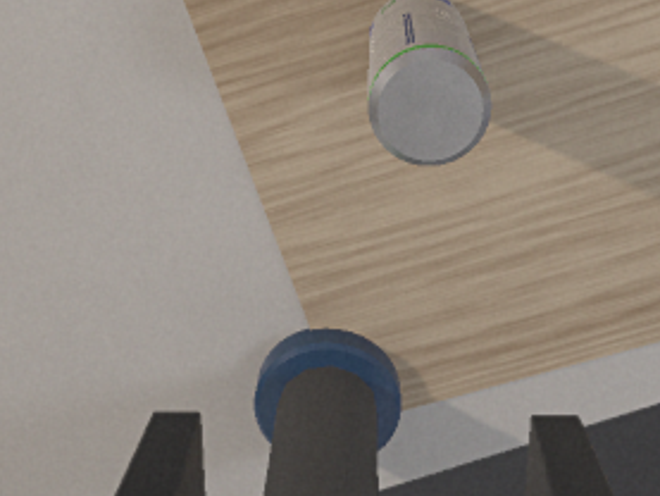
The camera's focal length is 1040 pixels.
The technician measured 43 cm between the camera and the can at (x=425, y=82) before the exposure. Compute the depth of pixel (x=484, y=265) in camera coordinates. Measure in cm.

61.1

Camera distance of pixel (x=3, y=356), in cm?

65.3

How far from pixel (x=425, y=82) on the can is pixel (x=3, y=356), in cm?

35.4

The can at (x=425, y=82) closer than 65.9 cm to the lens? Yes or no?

Yes.

